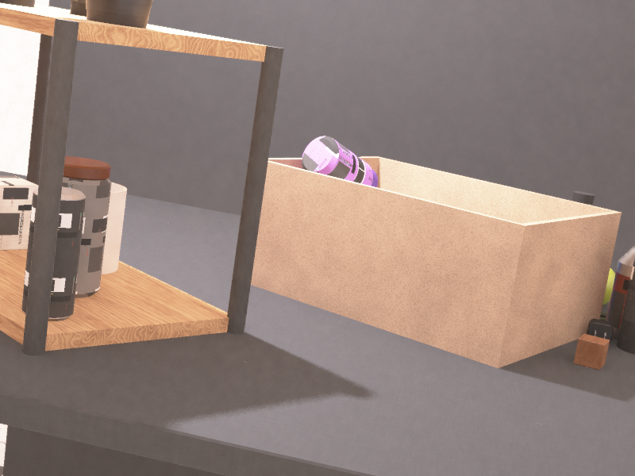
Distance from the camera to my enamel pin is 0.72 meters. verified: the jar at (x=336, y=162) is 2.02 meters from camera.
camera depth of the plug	1.98 meters
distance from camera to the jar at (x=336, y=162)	2.02 meters
